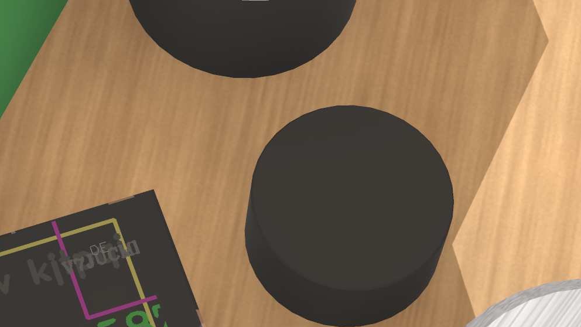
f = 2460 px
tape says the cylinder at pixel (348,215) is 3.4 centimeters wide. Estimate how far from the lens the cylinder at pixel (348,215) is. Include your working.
Real size = 3.4 cm, as given
Edges: (251, 186), (443, 245)
Size in the image = sqrt((443 - 251)^2 + (245 - 186)^2) = 201 px
Depth = focal length * real size / size in the image = 2460 * 3.4 / 201 = 41.6 cm
